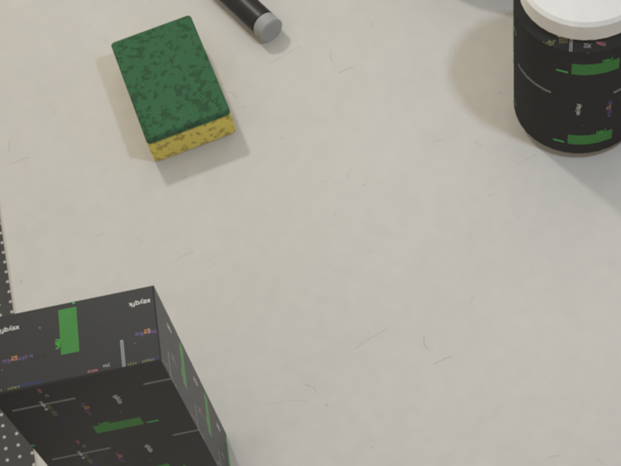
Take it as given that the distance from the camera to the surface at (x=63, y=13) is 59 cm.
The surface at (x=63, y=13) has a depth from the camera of 59 cm.
